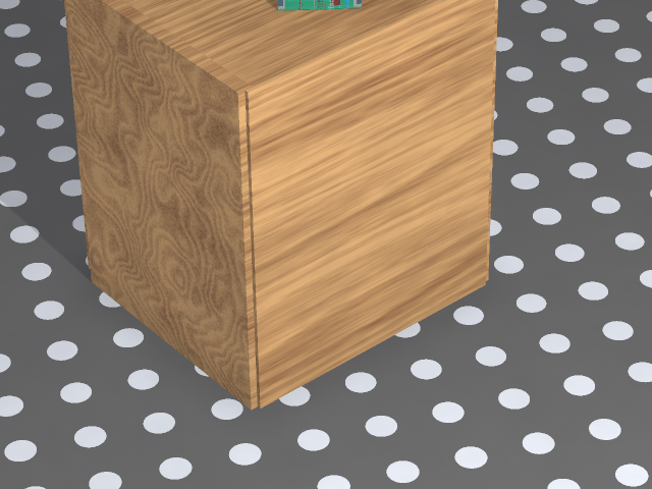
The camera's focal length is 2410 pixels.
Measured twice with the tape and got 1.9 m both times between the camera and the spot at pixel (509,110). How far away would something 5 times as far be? 9.5 m
